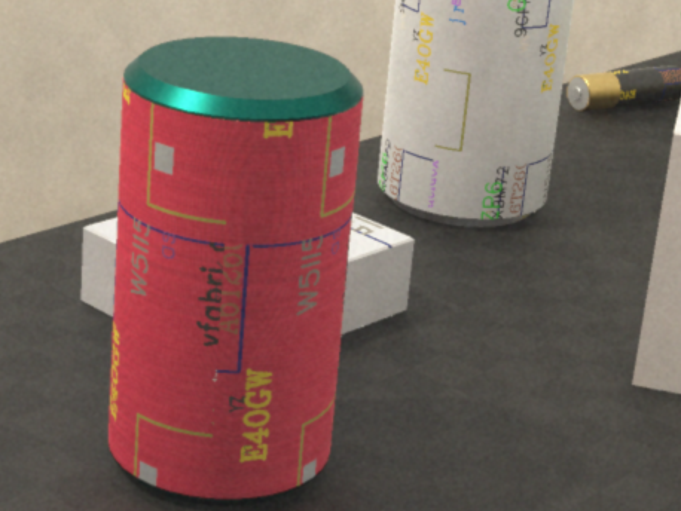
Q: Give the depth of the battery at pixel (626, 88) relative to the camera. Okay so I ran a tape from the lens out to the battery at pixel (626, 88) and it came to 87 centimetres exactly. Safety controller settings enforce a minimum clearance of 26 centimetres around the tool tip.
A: 87 centimetres
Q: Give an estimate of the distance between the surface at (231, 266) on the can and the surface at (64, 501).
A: 9 centimetres
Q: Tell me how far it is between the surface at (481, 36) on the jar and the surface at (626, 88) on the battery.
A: 22 centimetres
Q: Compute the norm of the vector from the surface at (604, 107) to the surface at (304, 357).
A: 43 centimetres
